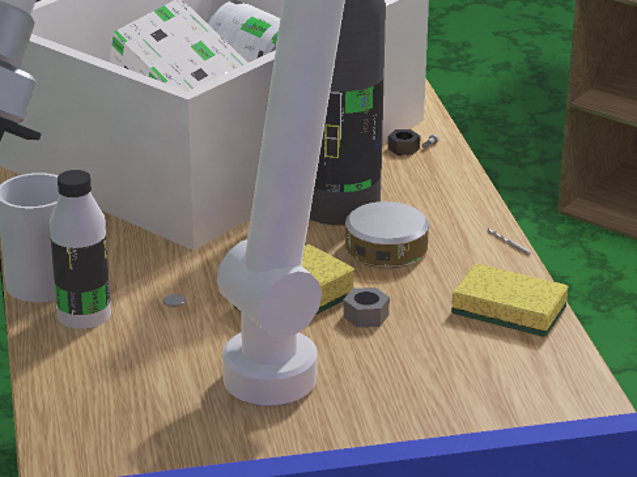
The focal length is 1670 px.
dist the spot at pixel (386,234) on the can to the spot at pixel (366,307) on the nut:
12 cm
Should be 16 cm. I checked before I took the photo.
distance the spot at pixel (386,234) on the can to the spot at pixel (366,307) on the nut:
16 cm
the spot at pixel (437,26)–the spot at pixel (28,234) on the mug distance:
367 cm
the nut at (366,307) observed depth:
215 cm
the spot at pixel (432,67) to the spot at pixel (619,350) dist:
168 cm
